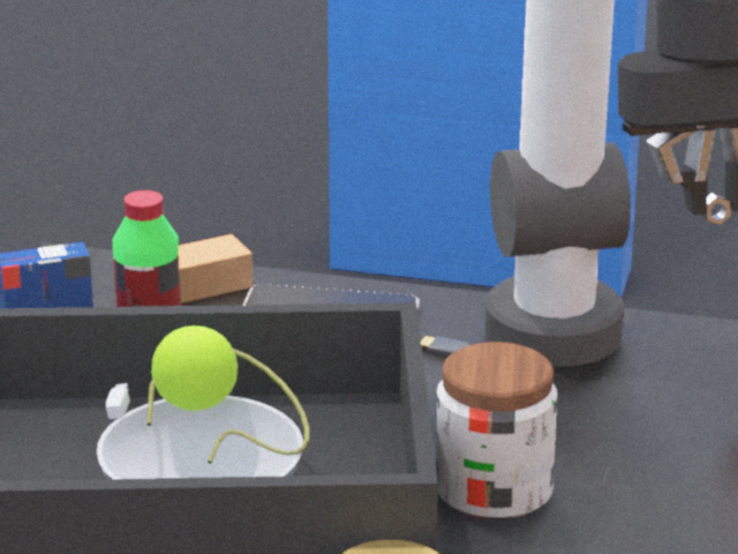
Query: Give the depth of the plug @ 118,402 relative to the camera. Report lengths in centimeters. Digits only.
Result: 158
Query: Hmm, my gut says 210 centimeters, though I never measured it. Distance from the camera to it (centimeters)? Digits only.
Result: 158
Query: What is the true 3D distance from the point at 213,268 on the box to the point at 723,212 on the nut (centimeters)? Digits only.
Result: 60
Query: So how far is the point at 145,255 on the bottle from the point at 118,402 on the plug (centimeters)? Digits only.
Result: 19
